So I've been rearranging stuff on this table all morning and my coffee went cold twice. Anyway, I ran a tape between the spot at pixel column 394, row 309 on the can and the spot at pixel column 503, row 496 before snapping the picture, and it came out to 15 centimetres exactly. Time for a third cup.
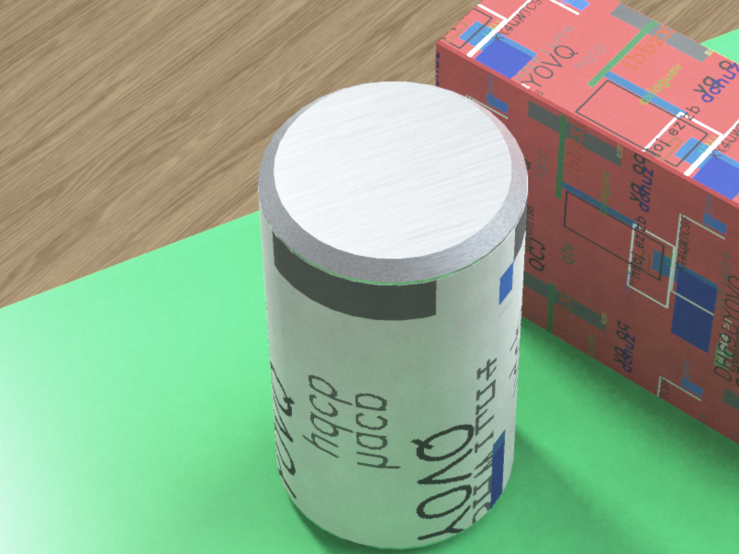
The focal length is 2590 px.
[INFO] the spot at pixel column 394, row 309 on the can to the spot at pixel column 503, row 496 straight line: 15 centimetres
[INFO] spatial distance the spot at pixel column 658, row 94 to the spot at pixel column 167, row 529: 24 centimetres
